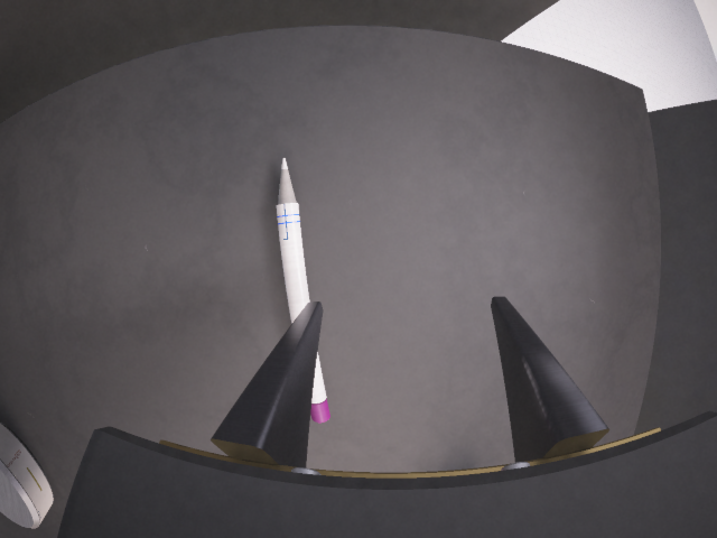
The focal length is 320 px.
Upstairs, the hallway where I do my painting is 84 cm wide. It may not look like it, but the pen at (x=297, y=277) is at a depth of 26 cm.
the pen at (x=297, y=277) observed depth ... 26 cm.
